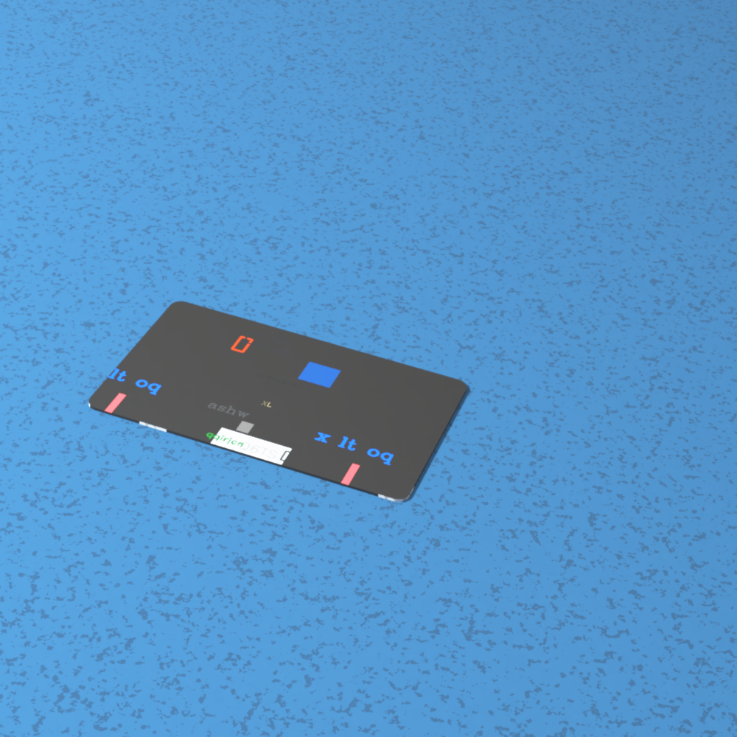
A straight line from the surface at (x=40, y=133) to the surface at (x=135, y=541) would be 0.2 m long.
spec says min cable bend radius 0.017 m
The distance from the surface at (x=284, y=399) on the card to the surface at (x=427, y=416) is 0.04 m.
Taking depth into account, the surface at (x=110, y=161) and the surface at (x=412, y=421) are 0.15 m apart.
